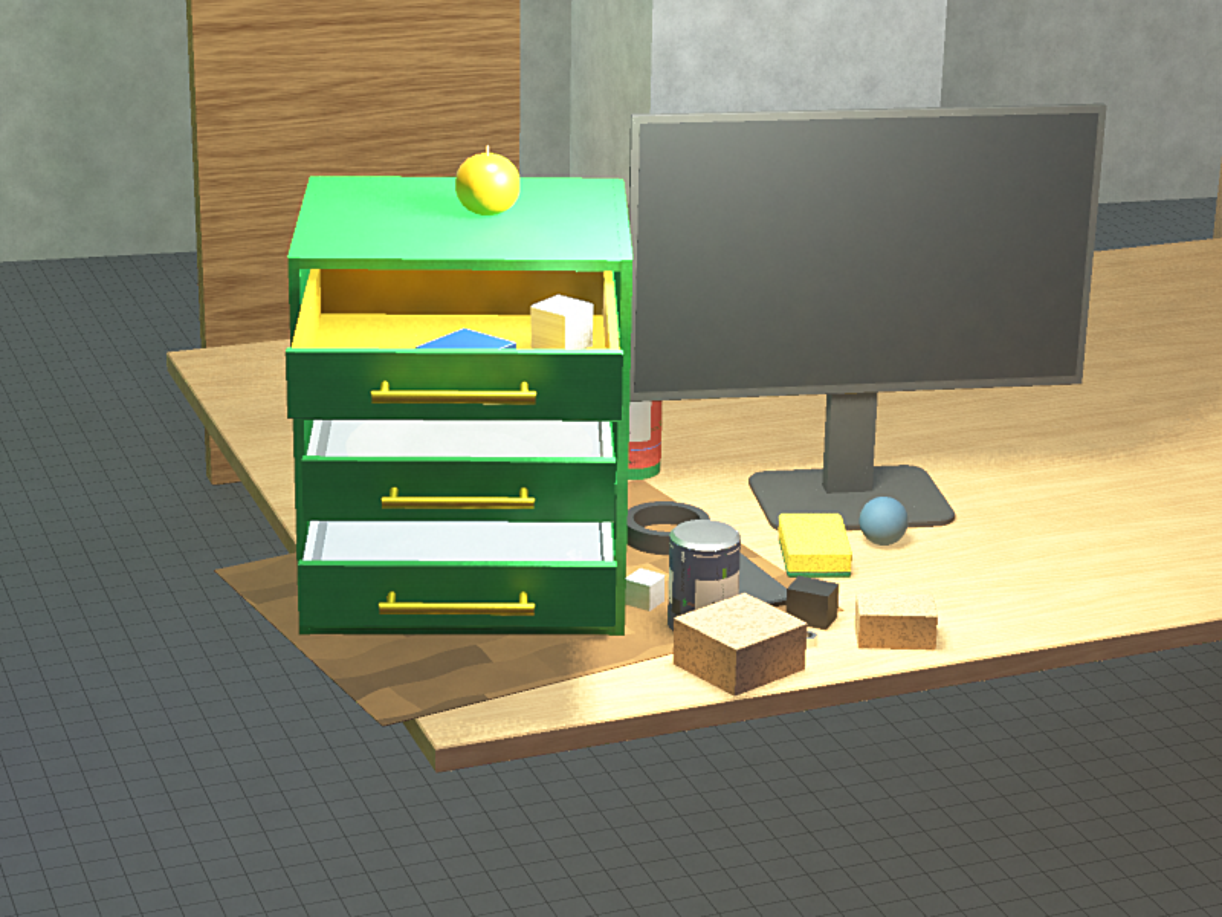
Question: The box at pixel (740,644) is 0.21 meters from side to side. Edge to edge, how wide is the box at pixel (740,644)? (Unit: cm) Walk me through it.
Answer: Real size ~ 21.0 cm, as given
Answer: 21.0 cm
